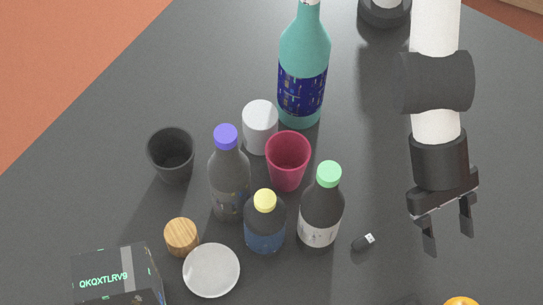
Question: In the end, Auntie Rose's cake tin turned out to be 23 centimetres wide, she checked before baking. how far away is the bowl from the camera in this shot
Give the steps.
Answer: True size ~ 8.3 cm
Edge pixels: (182, 270), (239, 270)
Apparent size = 239 - 182 = 57 px
Focal length ~ 650 px
Distance = focal length * true size / apparent size = 650 * 8.3 / 57 = 94.6 cm
